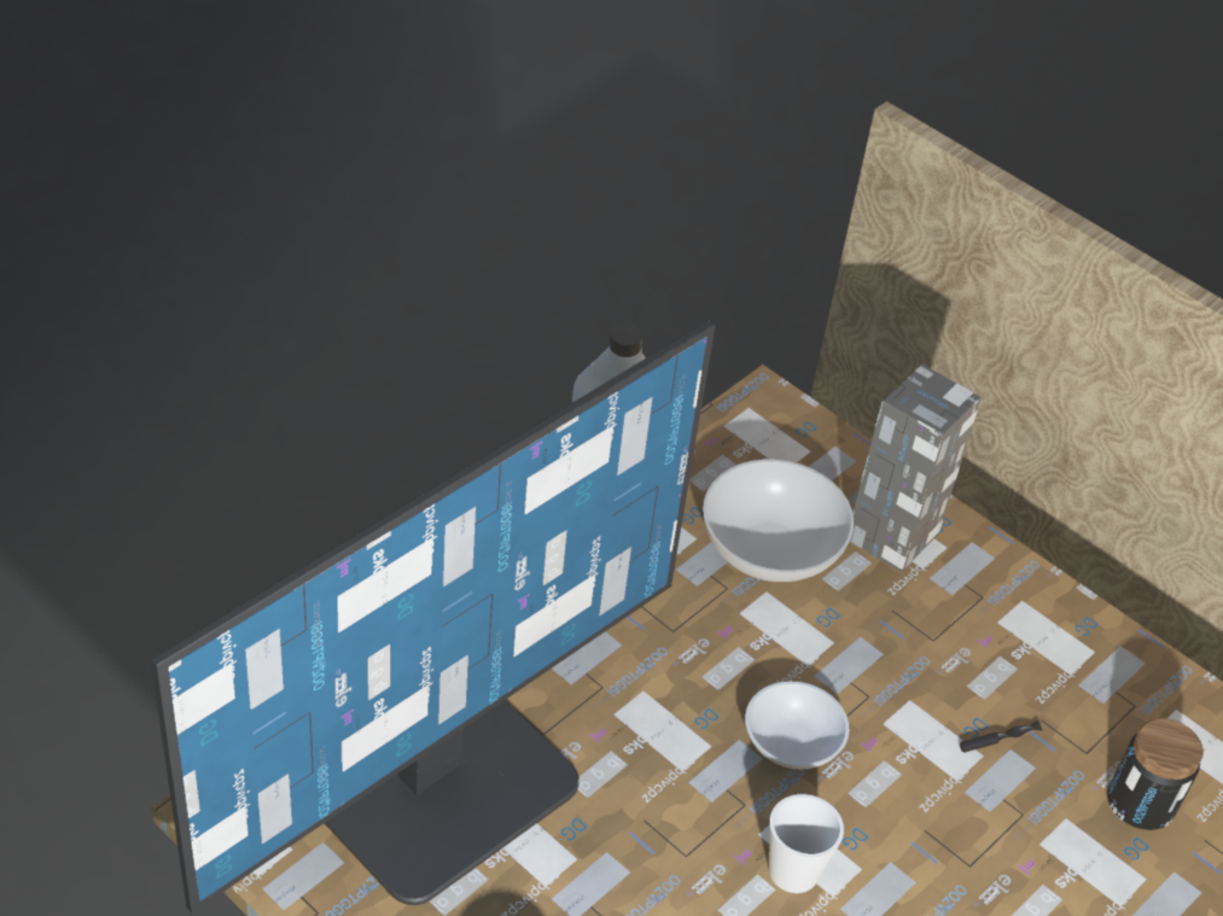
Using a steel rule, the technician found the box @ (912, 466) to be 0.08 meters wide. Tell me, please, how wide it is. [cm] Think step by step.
True span ≈ 8.0 cm (as stated)
So the width is 8.0 cm.
